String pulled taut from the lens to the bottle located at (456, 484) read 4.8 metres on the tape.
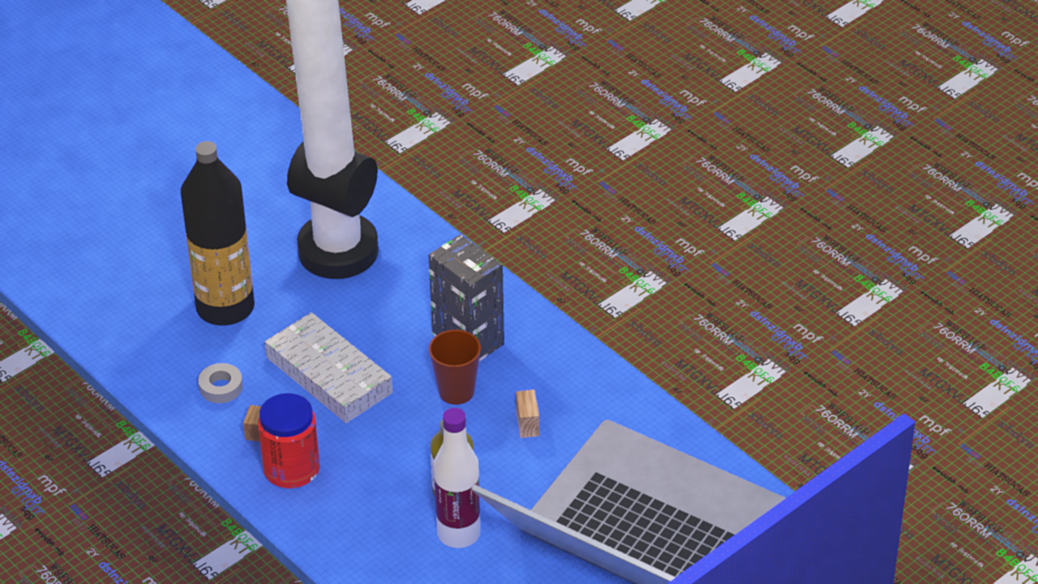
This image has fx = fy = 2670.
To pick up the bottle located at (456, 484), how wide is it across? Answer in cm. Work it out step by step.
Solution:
Distance = 480.0 cm (as stated)
Edge pixels: (435, 478), (478, 477)
Apparent size = √((478 - 435)² + (478 - 477)²) = 43 px
Real size = distance × apparent size / focal length = 480.0 × 43 / 2670 = 7.7 cm
